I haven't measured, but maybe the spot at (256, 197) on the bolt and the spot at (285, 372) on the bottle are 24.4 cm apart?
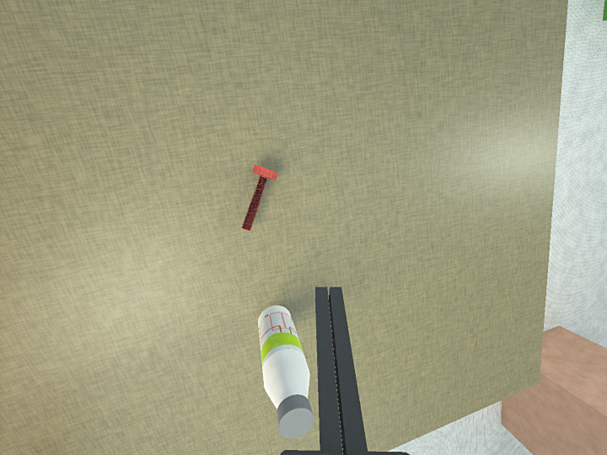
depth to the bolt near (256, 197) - 28.5 cm
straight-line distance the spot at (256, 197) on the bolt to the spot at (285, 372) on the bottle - 18.5 cm
